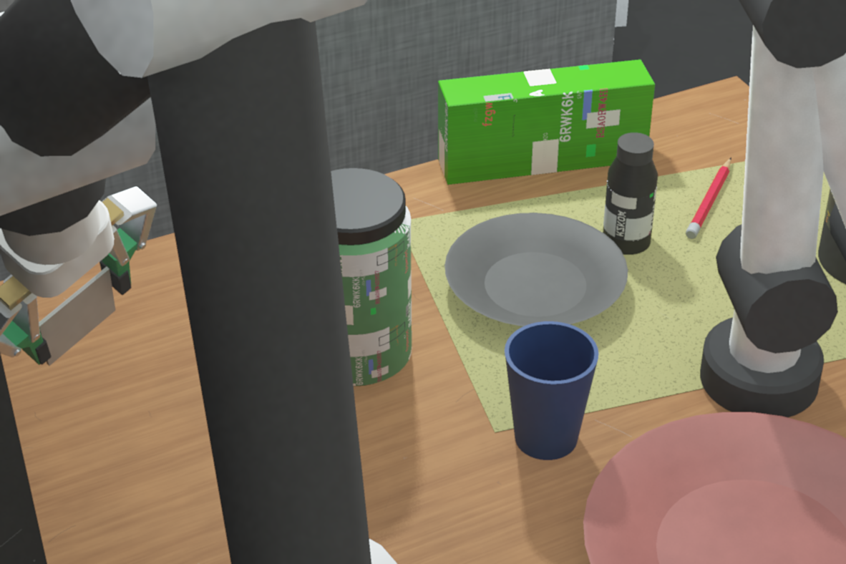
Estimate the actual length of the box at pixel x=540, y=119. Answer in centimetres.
Maybe 19.4 cm.
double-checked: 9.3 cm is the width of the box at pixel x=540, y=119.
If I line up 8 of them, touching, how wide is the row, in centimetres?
That would be 74.4 cm.
